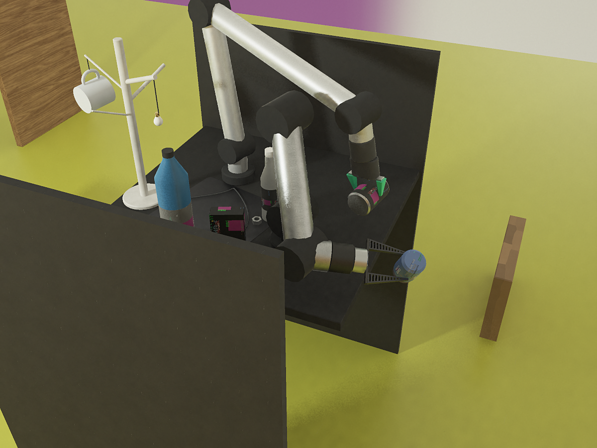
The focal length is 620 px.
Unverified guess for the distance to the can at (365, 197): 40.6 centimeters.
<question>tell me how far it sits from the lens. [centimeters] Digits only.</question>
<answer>165.6</answer>
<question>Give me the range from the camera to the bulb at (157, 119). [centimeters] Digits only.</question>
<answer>170.3</answer>
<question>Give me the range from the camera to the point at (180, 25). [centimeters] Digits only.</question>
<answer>609.9</answer>
